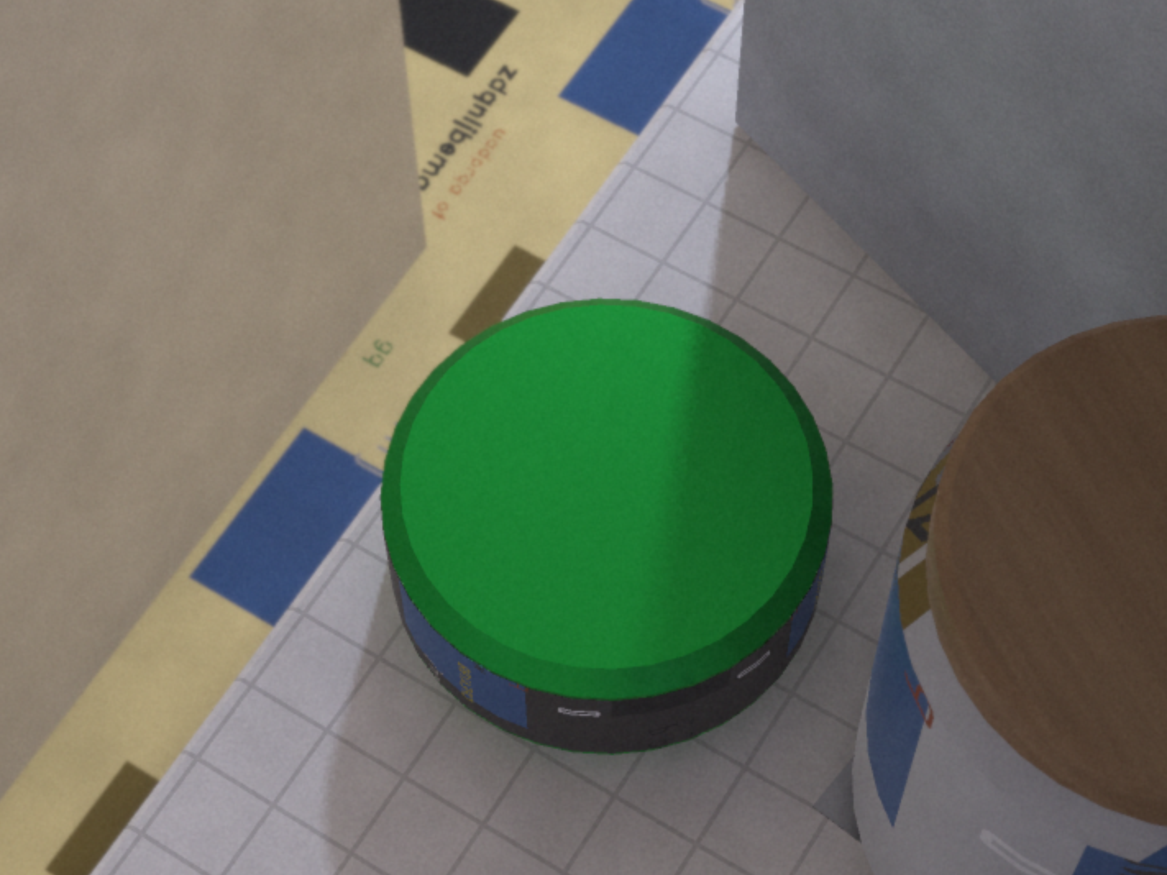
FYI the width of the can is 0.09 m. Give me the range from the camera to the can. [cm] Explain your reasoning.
Actual size = 9.0 cm, as given
Opposite edges: (383, 526), (829, 526)
Size in pixels = 829 − 383 = 446 px
Focal length ≈ 2490 px
Distance = focal length × actual size ÷ size in pixels = 2490 × 9.0 ÷ 446 = 50.2 cm
